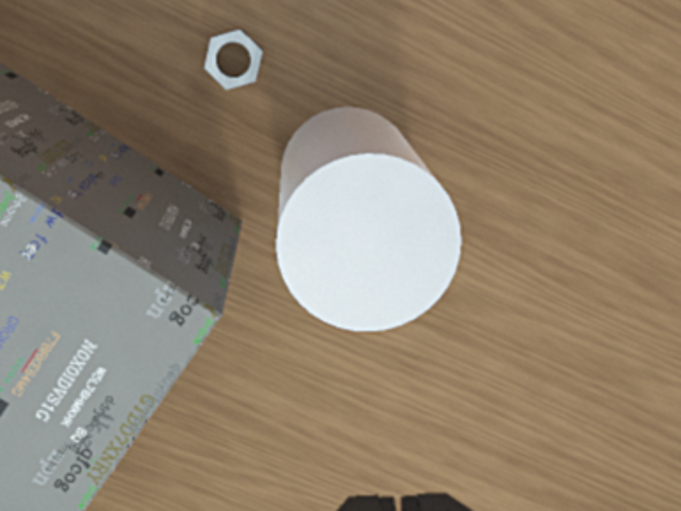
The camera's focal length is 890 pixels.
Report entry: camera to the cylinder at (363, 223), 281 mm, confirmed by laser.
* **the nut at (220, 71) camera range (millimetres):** 368
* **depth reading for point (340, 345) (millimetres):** 418
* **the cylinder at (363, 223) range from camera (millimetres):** 281
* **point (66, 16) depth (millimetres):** 369
